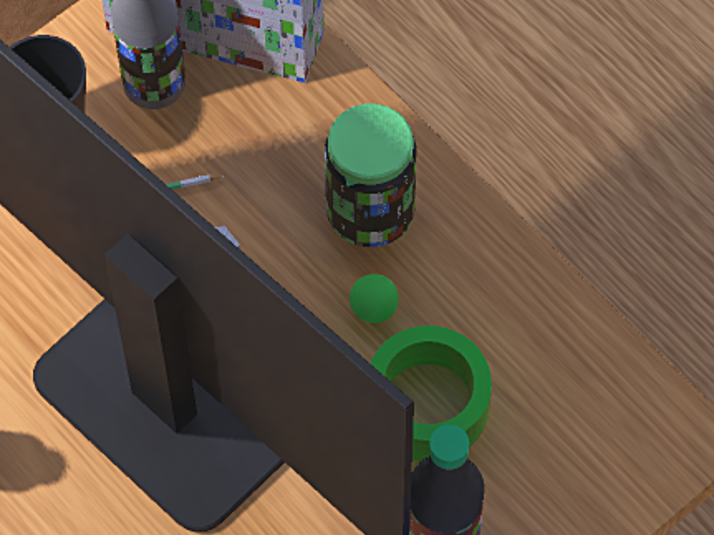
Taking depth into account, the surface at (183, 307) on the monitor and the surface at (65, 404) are 24 centimeters apart.
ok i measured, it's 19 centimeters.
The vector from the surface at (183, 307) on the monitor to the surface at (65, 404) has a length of 19 centimeters.
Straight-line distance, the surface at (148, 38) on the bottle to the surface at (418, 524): 39 centimeters.
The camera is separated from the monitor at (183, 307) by 166 centimeters.
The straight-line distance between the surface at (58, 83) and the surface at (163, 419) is 26 centimeters.
